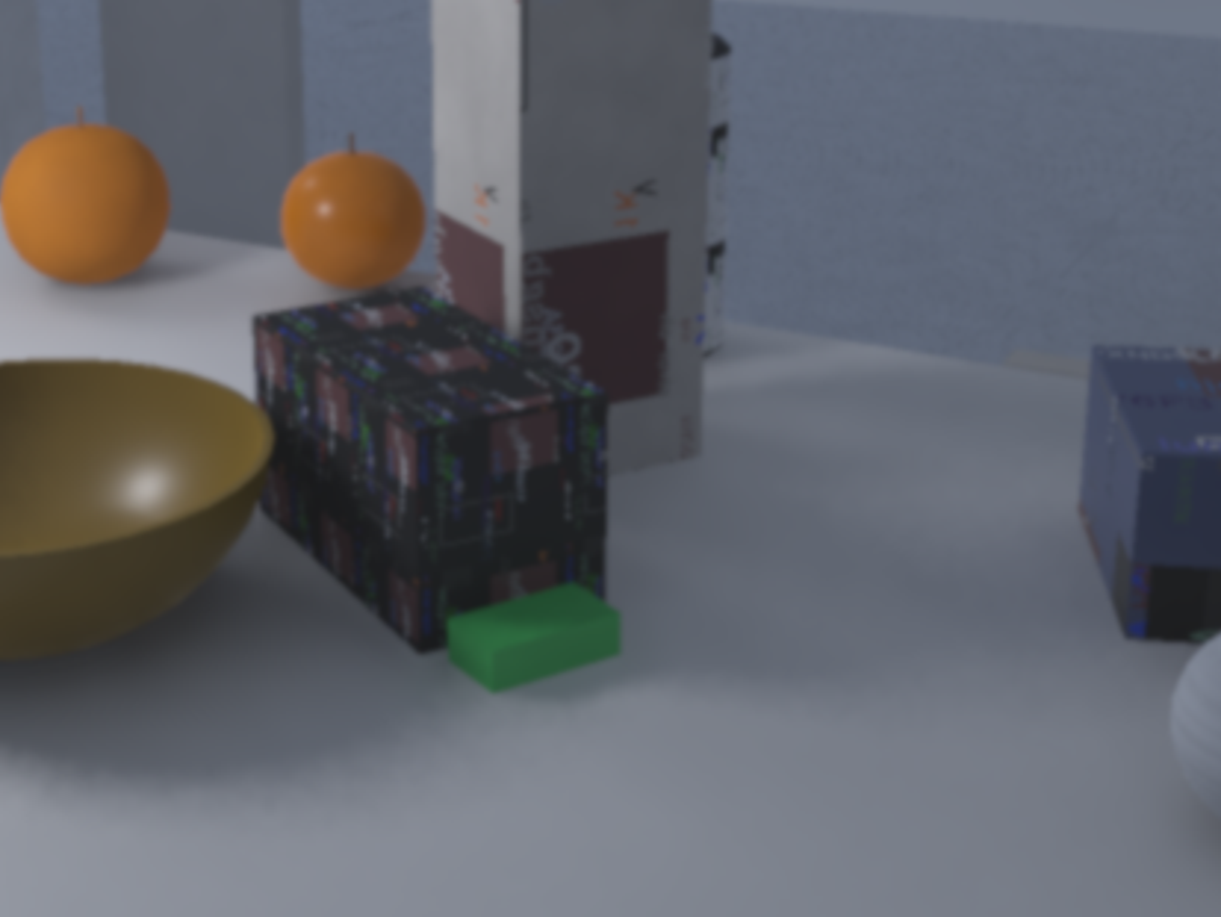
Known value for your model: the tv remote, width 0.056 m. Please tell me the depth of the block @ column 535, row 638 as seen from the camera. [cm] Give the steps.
Actual size: about 2.6 cm
Edge pixels: (522, 596), (546, 675)
Apparent size = sqrt((546 - 522)^2 + (675 - 596)^2) = 83 px
Focal length: about 2130 px
Depth = focal length * actual size / apparent size = 2130 * 2.6 / 83 = 66.7 cm
